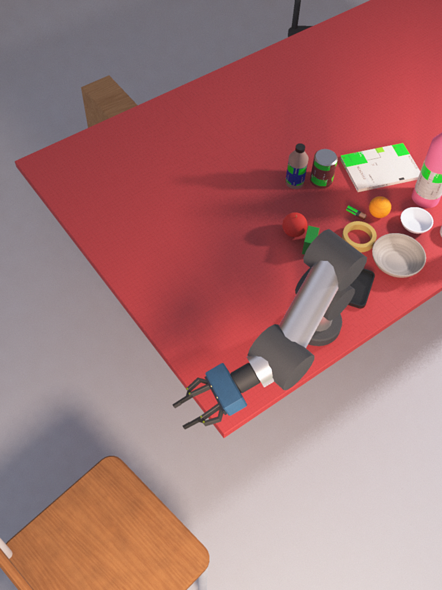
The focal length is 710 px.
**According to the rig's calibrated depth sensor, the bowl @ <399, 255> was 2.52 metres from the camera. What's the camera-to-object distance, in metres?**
2.52

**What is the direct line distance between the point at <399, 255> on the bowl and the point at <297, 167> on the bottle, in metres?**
0.49

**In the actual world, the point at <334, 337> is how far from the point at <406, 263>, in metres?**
0.43

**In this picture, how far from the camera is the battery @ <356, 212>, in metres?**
2.61

